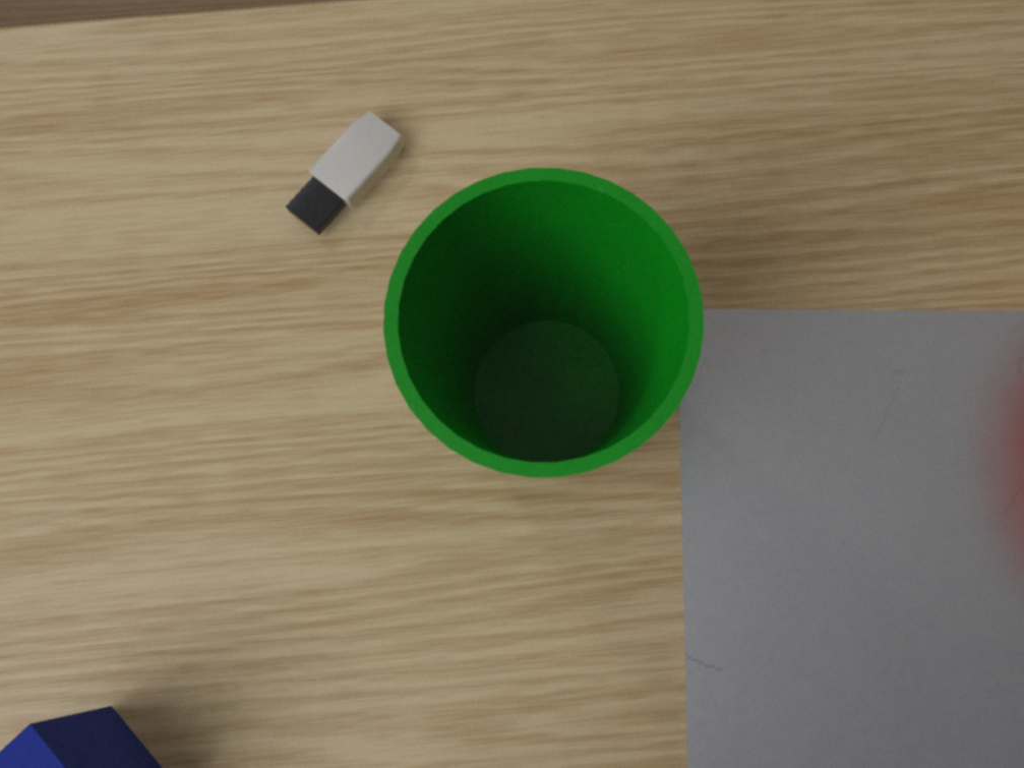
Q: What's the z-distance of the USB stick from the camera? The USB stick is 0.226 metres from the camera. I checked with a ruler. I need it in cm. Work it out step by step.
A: Depth = 22.6 cm (from the question)
So the depth is 22.6 cm.
